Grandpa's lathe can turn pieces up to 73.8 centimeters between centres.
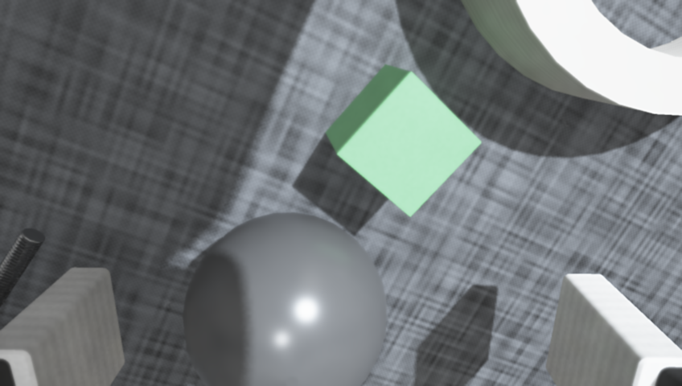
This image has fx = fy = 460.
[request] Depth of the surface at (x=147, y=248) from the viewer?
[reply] Roughly 11.4 centimeters.
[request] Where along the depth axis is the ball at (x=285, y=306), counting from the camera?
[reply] Roughly 8 centimeters.
